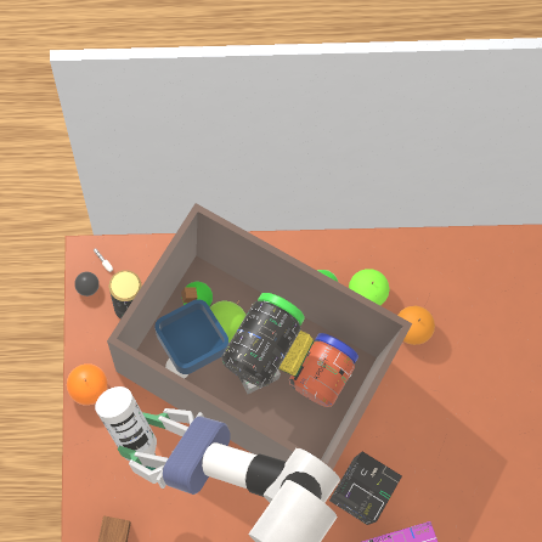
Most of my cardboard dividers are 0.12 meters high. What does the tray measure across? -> 0.1 meters
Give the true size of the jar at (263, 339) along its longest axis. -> 0.13 meters
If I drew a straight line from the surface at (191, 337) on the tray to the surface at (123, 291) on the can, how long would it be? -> 0.14 meters
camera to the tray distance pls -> 1.65 meters
